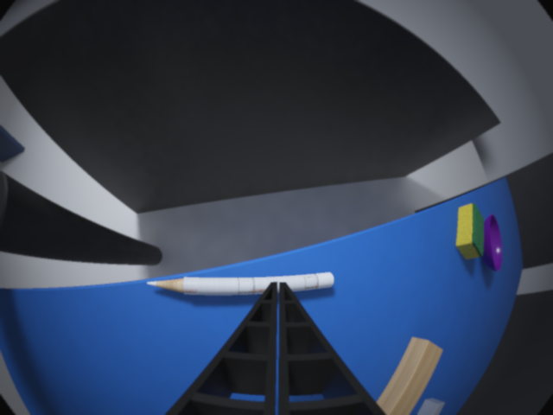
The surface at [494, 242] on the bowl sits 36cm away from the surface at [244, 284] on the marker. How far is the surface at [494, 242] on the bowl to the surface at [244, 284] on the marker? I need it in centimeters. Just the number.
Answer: 36
